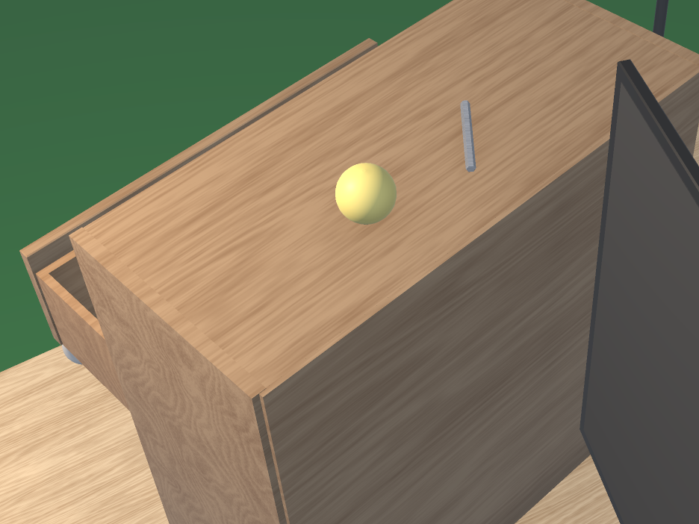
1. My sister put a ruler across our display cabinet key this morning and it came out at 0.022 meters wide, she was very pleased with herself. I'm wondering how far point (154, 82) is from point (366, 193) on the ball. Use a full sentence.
The direct distance between point (366, 193) on the ball and point (154, 82) works out to 2.426 meters.
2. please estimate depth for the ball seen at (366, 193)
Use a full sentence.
Relative to the camera, the ball seen at (366, 193) sits at a depth of 0.751 meters.
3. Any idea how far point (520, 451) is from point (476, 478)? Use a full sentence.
The segment joining point (520, 451) and point (476, 478) has a length of 0.055 meters.
